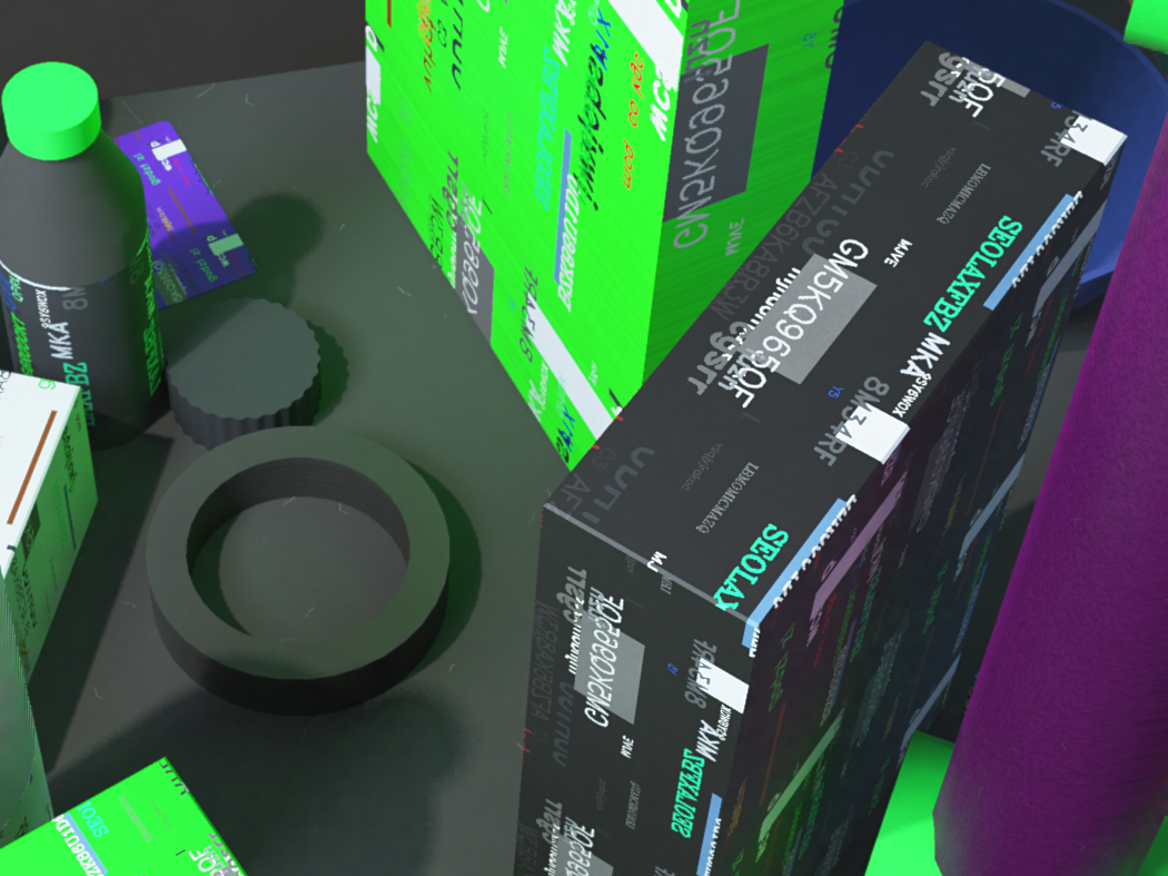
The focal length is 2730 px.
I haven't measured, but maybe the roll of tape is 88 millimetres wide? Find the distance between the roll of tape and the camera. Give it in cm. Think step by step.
Real span ≈ 10.2 cm
Edges: (147, 571), (448, 571)
Span in the image = 448 − 147 = 301 px
Depth = focal length × real span ÷ span in the image = 2730 × 10.2 ÷ 301 = 92.5 cm
